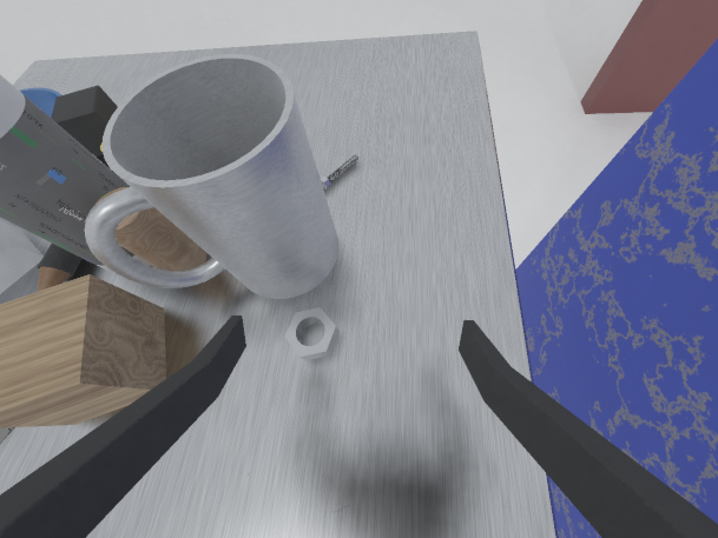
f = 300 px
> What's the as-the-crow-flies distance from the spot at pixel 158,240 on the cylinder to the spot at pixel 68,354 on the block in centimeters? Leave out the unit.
6.9
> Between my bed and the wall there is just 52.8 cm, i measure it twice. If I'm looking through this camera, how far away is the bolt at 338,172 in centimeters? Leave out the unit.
22.8
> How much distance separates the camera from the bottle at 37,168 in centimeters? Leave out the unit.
14
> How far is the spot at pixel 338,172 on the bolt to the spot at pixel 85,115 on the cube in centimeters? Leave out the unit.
21.6
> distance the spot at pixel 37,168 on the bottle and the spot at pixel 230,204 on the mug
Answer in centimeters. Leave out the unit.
11.3
